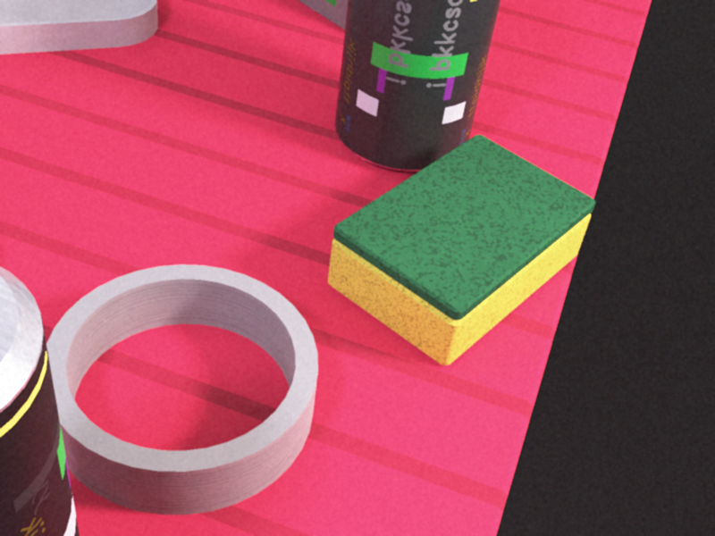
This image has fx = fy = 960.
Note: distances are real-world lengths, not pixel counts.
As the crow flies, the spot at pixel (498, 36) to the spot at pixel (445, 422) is 286 millimetres.
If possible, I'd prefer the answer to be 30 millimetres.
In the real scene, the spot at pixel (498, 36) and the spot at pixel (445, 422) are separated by 286 millimetres, point to point.
